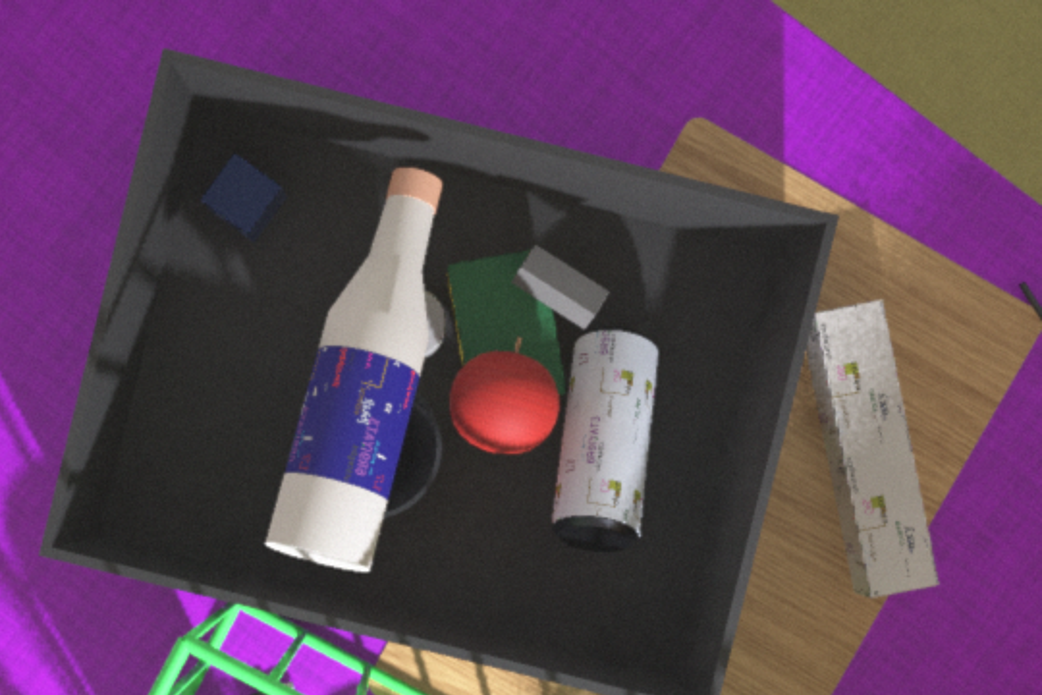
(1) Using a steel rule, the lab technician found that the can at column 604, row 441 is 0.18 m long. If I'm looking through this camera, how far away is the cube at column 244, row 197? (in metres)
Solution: 1.141 m
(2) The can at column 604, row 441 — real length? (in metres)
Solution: 0.18 m
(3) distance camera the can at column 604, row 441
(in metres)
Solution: 1.09 m
